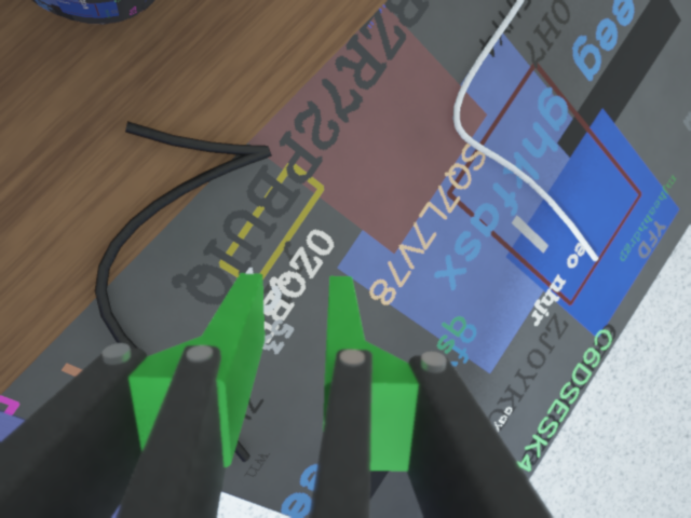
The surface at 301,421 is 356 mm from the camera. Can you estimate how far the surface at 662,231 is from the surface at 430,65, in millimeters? around 313 mm
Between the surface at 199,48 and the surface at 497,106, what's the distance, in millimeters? around 225 mm
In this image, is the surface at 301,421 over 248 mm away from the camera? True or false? true
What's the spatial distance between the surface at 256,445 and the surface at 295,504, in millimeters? around 66 mm
